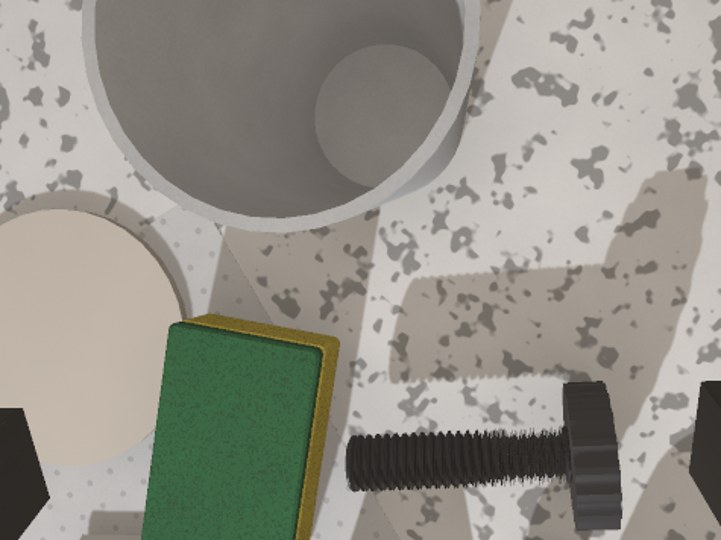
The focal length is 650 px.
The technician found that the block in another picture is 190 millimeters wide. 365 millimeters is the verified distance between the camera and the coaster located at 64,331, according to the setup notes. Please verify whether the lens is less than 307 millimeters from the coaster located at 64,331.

no

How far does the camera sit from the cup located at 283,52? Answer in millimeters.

approx. 280 millimeters

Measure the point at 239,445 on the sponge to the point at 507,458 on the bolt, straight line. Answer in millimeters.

approx. 124 millimeters

